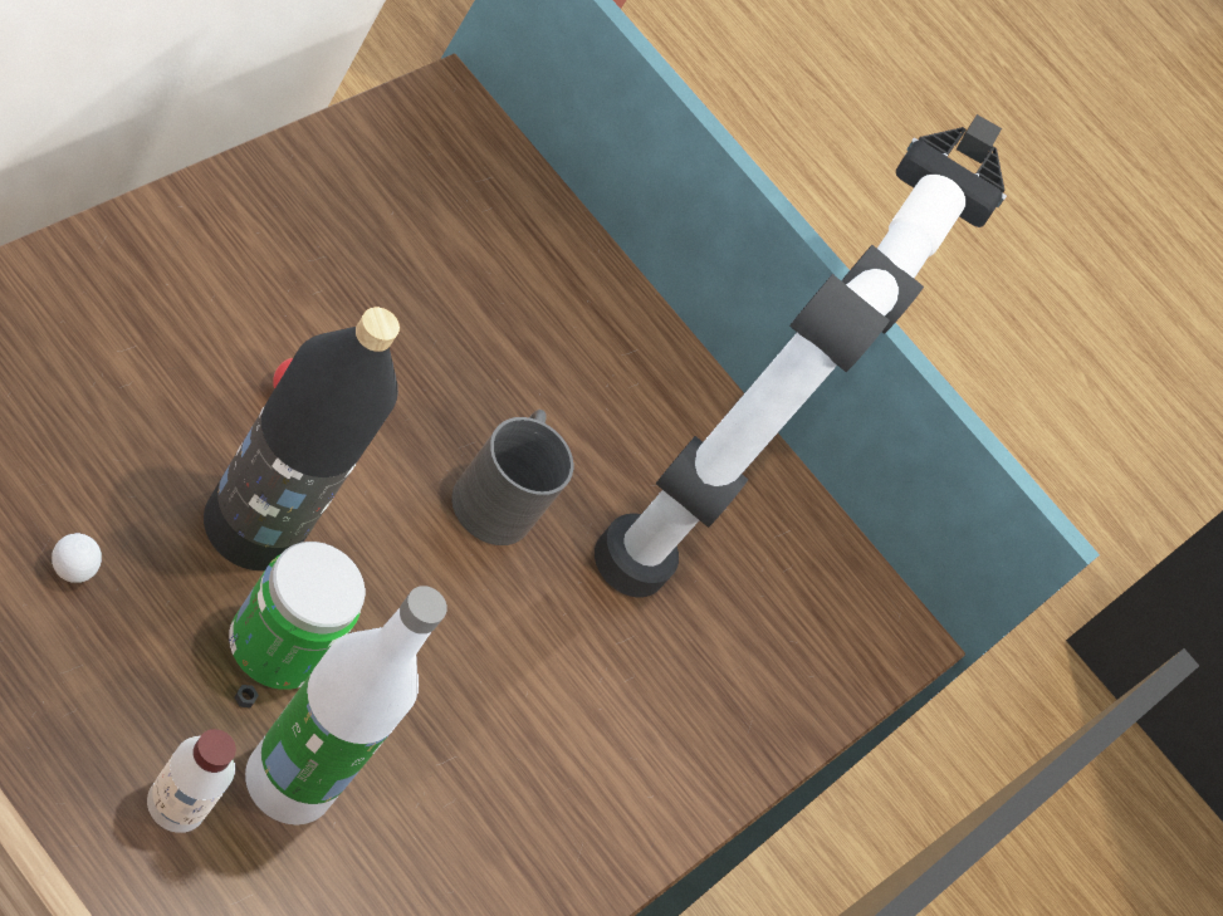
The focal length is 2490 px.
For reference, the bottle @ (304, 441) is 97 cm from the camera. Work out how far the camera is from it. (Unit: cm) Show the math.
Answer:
Depth: about 97.0 cm, as given
Answer: 97.0 cm
